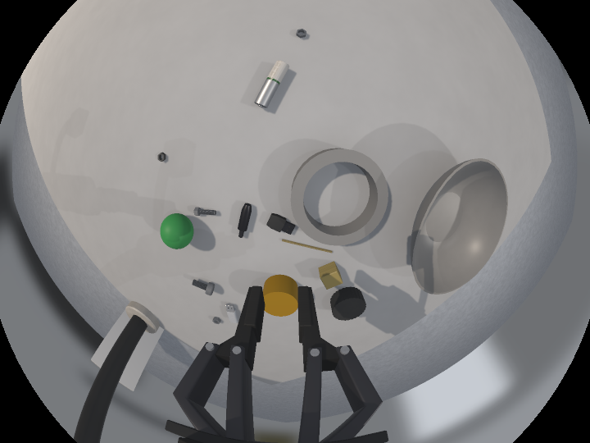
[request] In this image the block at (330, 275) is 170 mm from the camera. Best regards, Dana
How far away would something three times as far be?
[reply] 510 mm.
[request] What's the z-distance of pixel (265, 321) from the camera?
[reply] 223 mm.
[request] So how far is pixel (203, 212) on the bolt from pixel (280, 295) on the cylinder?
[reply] 103 mm.
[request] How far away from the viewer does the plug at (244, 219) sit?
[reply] 158 mm.
